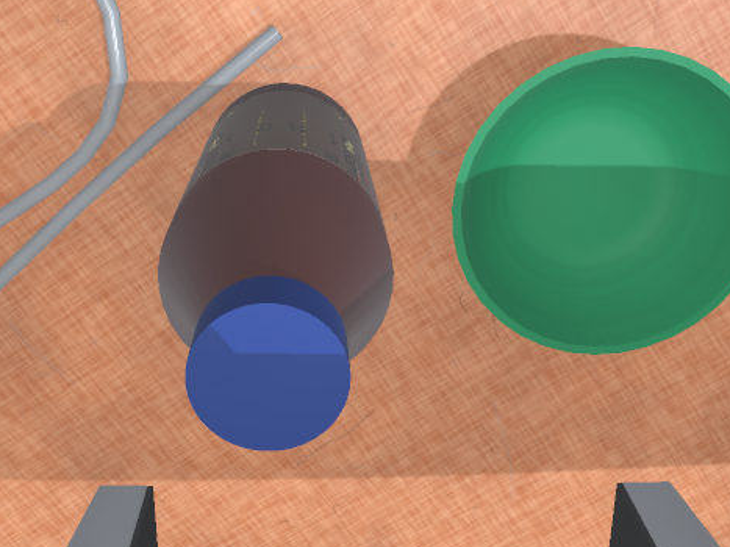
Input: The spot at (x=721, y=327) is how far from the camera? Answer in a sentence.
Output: I'd say 342 mm.
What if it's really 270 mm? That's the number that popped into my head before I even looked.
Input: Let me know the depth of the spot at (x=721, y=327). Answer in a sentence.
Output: The camera is 342 mm from the spot at (x=721, y=327).
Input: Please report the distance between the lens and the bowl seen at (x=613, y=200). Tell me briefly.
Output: Roughly 316 mm.
